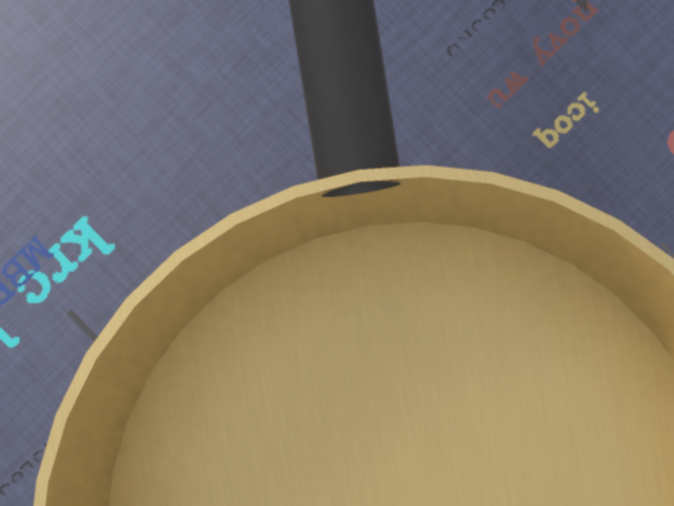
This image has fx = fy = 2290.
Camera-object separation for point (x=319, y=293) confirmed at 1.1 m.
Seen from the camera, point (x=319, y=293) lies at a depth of 1.1 m.
